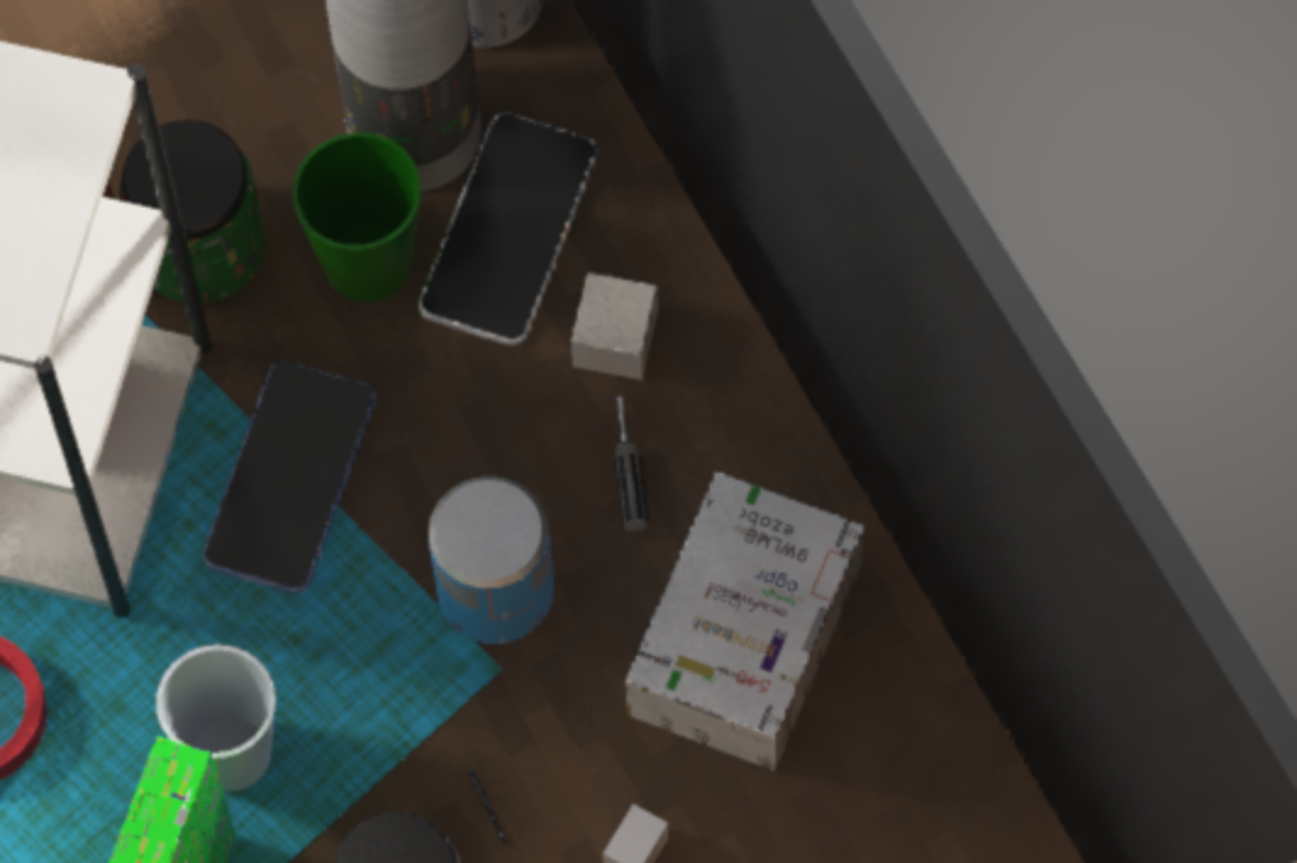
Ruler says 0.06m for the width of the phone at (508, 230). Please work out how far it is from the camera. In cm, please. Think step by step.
Real span = 6.0 cm (as stated)
Edge pixels: (457, 209), (559, 249)
Span in the image = √((559 − 457)² + (249 − 209)²) = 110 px
Focal length ≈ 5290 px
Distance from the camera = focal length × real span / span in the image = 5290 × 6.0 / 110 = 288.5 cm
